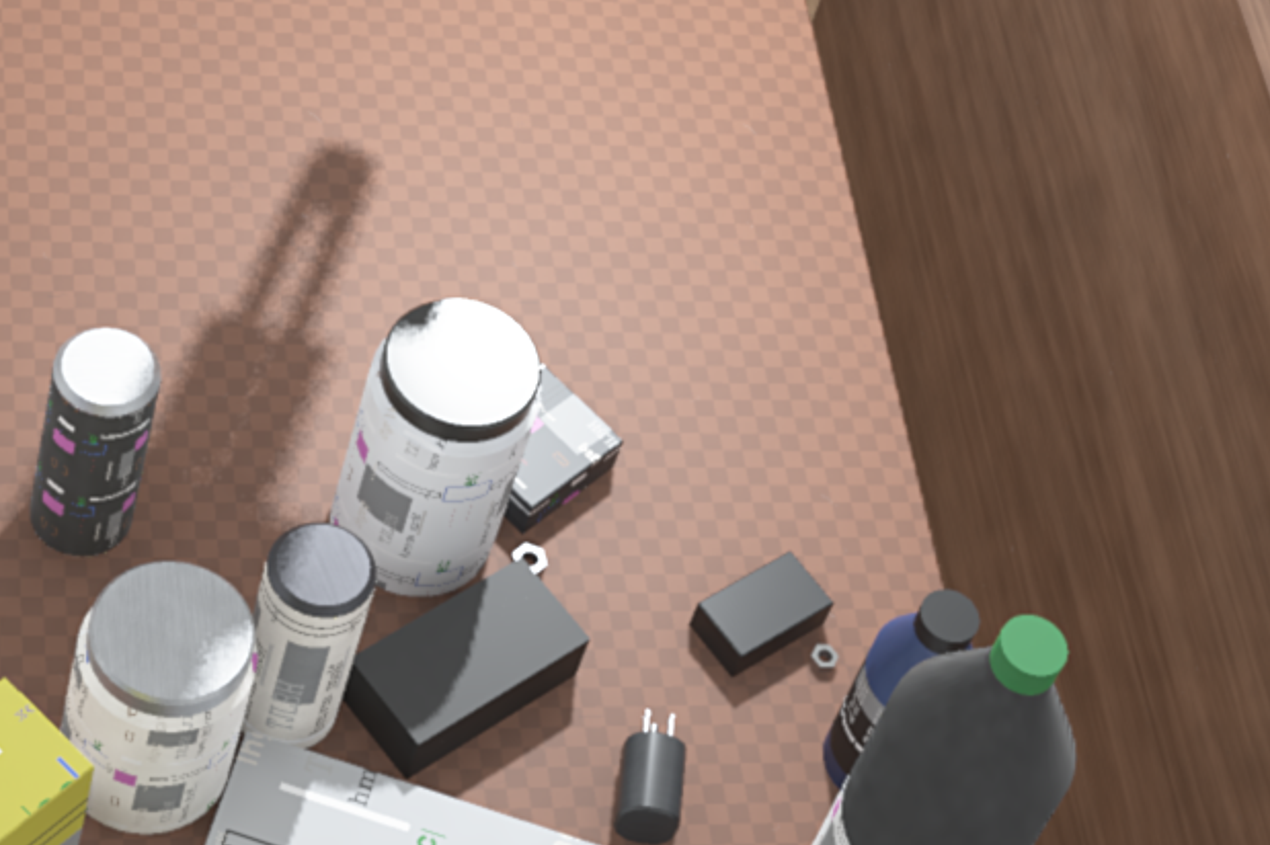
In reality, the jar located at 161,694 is 0.08m wide.
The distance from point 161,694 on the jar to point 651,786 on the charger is 0.27m.
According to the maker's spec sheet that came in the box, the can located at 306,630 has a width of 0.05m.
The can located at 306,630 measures 0.05m across.
